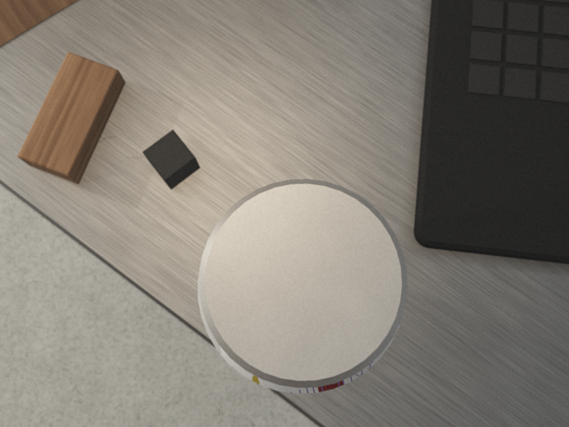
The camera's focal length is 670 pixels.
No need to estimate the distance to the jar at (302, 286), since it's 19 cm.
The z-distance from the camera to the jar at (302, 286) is 19 cm.
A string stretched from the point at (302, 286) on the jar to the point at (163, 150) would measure 17 cm.
